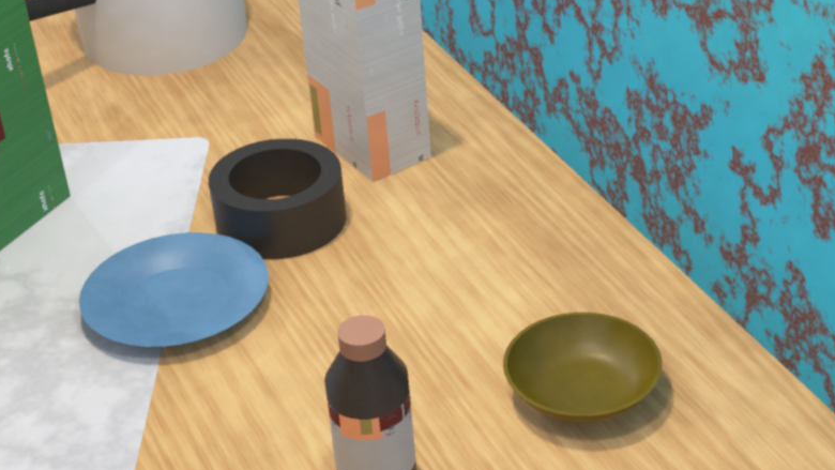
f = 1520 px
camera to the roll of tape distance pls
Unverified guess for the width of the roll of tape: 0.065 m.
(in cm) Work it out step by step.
True size ≈ 10.4 cm
Endpoints: (213, 206), (342, 191)
Apparent size = sqrt((342 - 213)^2 + (206 - 191)^2) = 130 px
Distance from the camera = focal length * true size / apparent size = 1520 * 10.4 / 130 = 121.6 cm
